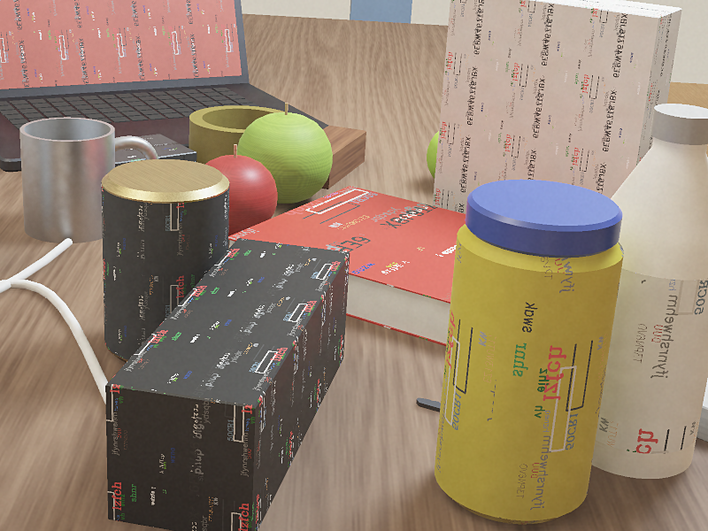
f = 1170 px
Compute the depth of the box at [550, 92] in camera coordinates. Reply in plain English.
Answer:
It's about 867 mm away.
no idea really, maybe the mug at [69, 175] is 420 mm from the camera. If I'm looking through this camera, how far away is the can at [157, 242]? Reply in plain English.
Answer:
Roughly 657 mm from the viewpoint.
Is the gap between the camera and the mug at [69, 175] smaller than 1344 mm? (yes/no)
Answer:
yes
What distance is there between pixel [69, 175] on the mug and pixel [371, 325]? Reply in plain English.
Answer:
~259 mm
